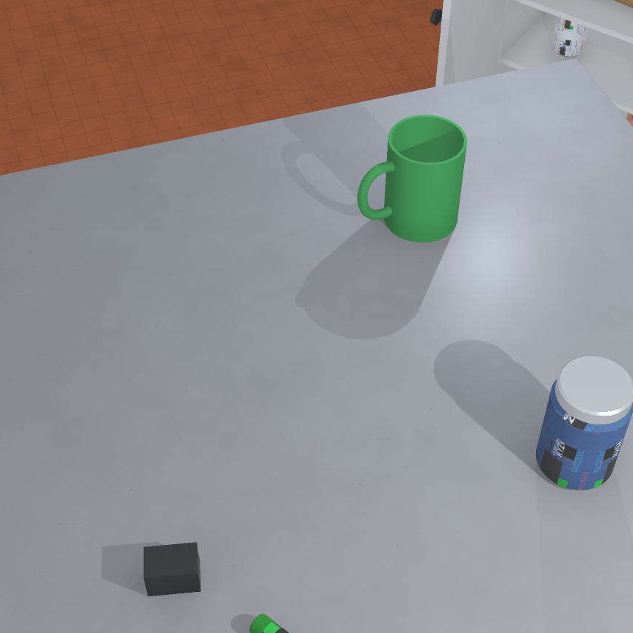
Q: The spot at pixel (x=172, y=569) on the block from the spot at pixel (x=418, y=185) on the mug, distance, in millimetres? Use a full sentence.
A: The straight-line distance between the spot at pixel (x=172, y=569) on the block and the spot at pixel (x=418, y=185) on the mug is 442 millimeters.
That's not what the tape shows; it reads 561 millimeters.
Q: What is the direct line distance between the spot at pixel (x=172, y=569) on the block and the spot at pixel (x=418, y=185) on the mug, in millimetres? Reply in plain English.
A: Straight-line distance, the spot at pixel (x=172, y=569) on the block to the spot at pixel (x=418, y=185) on the mug: 561 millimeters.
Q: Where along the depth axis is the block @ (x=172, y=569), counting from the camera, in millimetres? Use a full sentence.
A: Measured from the camera, the block @ (x=172, y=569) is 1071 millimeters away.
